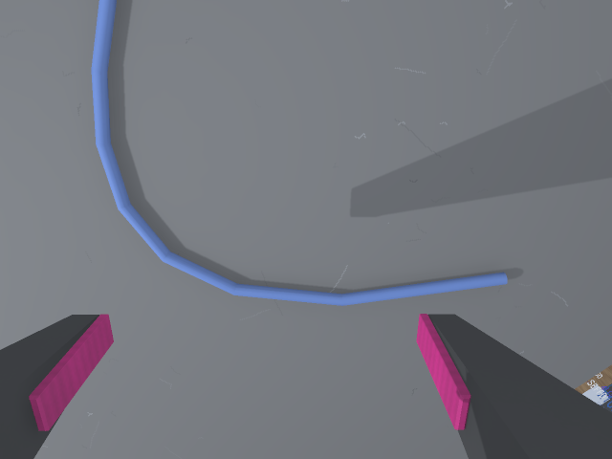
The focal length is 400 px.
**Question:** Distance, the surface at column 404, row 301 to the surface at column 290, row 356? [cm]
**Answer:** 5.1 centimetres

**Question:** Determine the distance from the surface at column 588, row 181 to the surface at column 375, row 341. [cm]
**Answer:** 9.5 centimetres

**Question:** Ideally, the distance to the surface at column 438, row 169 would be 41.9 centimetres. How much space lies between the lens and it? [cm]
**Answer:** 13.7 centimetres

